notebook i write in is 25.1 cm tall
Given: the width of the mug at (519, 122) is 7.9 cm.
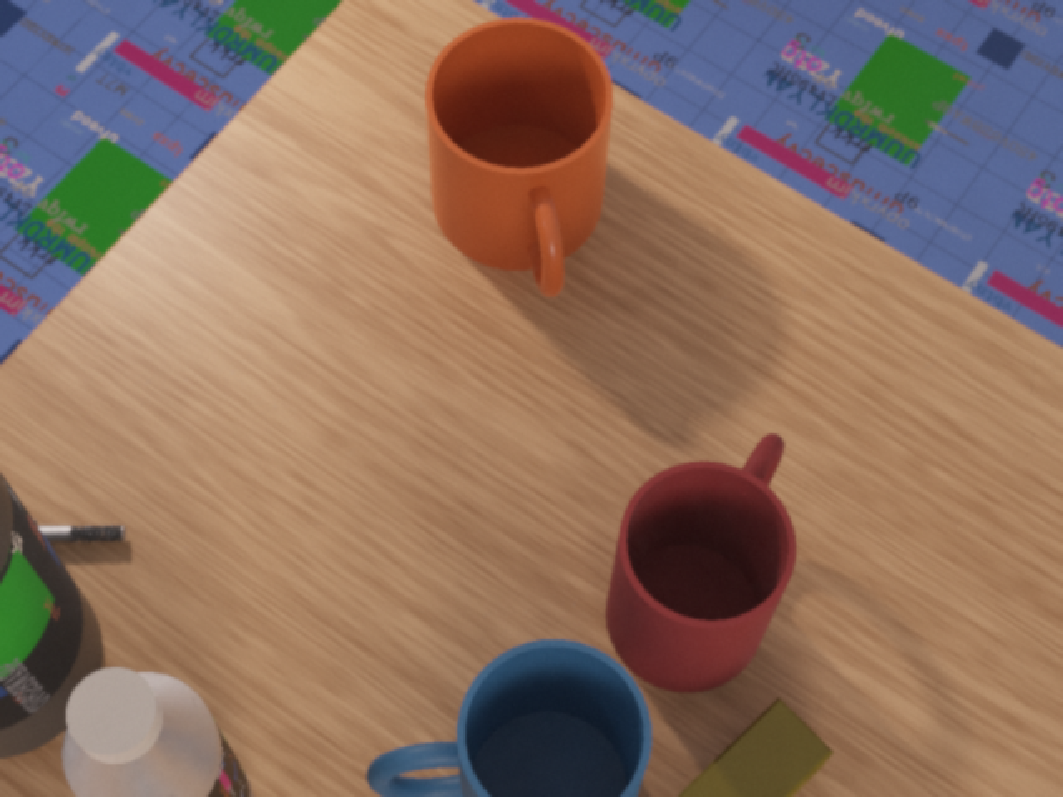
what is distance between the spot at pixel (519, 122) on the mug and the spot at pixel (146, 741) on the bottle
39.2 cm.
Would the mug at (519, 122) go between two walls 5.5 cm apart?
No.
